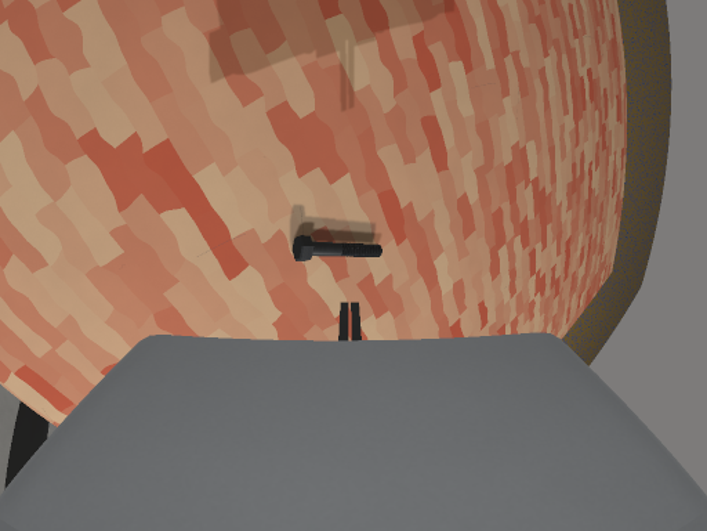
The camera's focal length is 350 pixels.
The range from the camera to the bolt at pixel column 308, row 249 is 22 centimeters.
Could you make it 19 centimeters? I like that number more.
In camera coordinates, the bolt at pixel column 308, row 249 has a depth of 22 centimeters.
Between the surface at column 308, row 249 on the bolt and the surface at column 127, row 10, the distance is 18 centimeters.
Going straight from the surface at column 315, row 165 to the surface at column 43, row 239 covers 17 centimeters.
